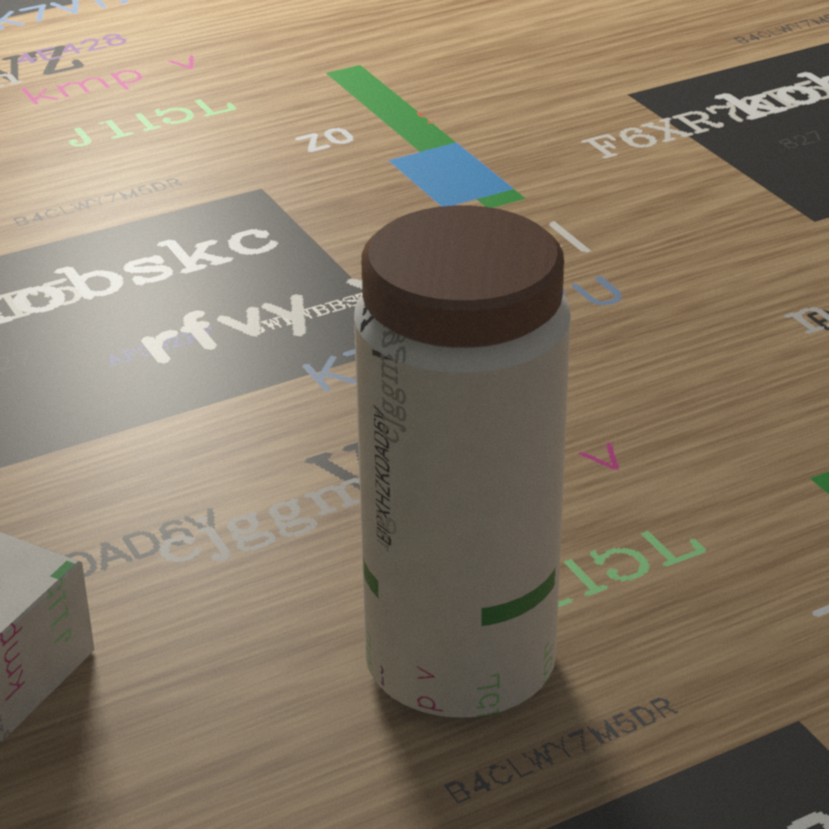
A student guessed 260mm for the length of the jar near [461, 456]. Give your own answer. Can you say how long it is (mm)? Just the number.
157

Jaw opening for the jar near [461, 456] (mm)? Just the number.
59

